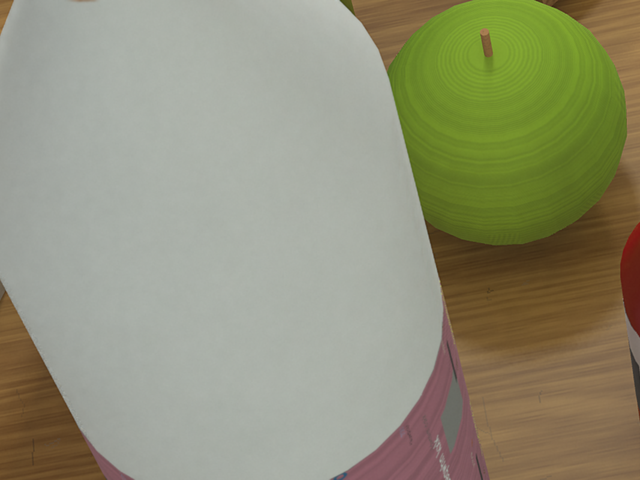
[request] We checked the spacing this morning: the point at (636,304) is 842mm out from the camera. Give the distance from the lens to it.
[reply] 842mm.
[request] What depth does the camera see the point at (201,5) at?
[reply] About 599mm.
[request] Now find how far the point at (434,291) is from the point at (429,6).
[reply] About 353mm.
